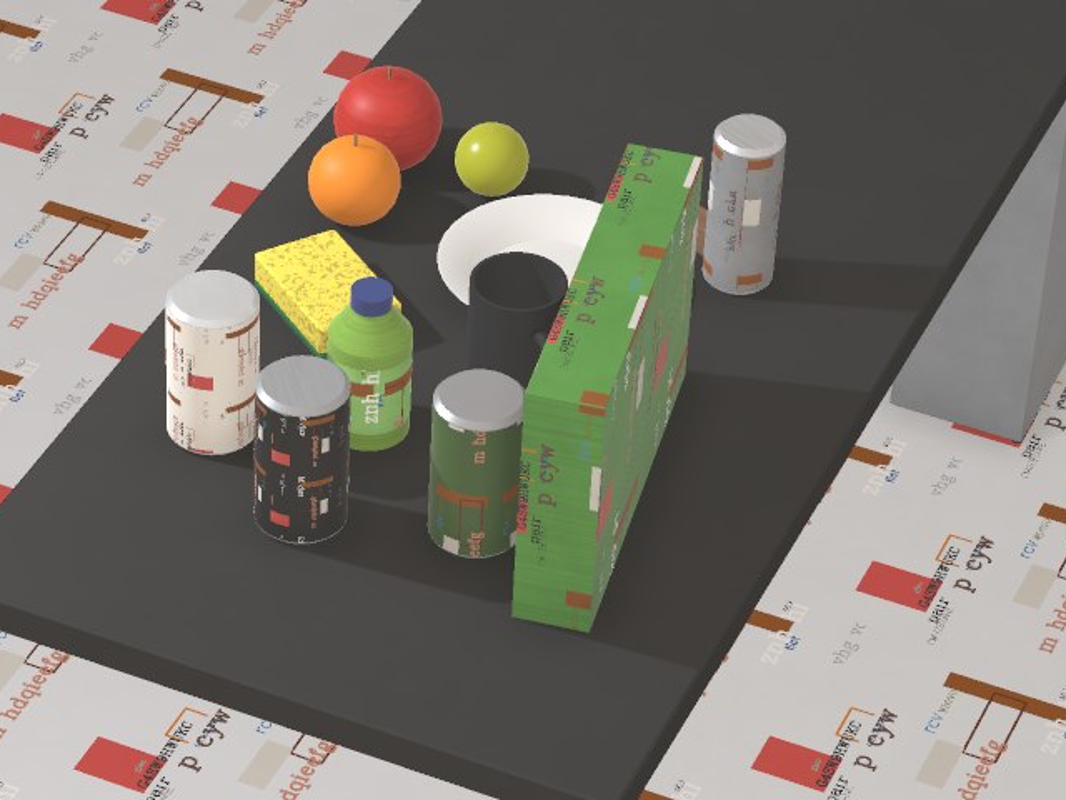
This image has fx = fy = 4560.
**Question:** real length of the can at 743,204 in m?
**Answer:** It comes to about 0.14 metres.

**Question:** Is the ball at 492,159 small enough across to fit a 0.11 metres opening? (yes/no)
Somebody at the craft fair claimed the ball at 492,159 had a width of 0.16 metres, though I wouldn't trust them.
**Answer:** Yes.

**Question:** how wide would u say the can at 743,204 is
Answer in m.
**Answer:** 0.05 metres or so.

